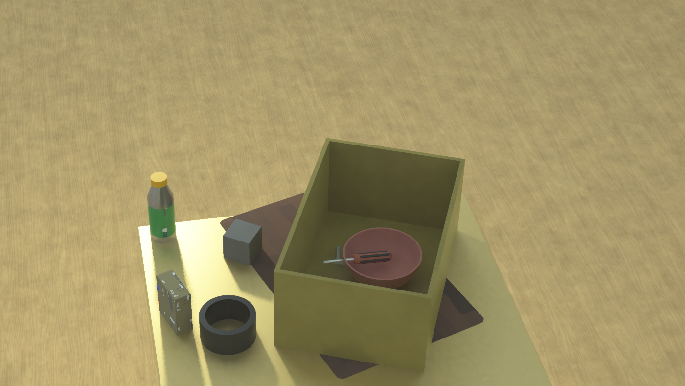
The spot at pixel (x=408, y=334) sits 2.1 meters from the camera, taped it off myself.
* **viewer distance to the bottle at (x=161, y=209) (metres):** 2.3
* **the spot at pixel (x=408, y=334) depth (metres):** 2.1
